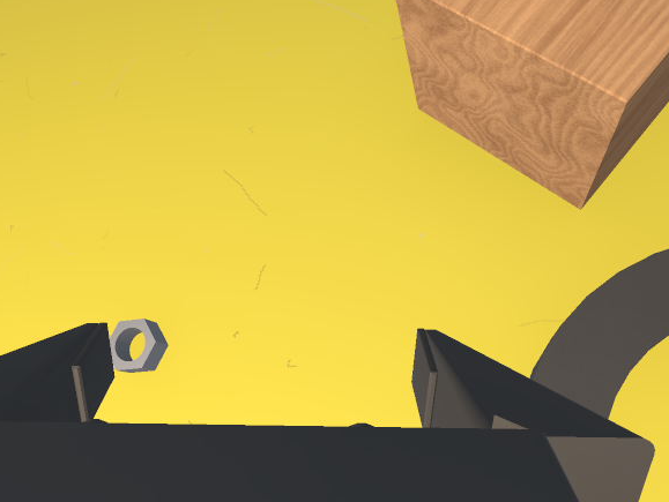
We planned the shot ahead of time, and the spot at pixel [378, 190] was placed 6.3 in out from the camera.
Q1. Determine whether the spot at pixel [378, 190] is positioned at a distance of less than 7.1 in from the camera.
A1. yes

